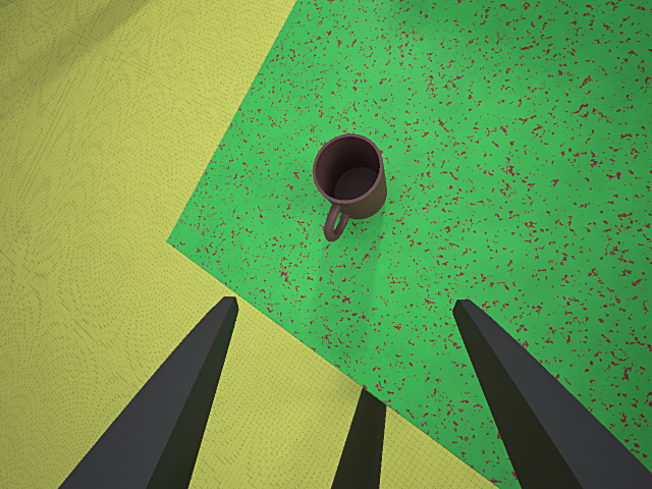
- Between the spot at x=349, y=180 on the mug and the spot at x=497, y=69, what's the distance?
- 206 millimeters
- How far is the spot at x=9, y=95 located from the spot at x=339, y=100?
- 2590 millimeters
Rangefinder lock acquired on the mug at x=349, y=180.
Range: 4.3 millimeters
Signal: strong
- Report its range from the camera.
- It looks closer to 338 millimeters, so I'd double-check that 4.3 millimeters.
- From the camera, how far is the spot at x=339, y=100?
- 355 millimeters
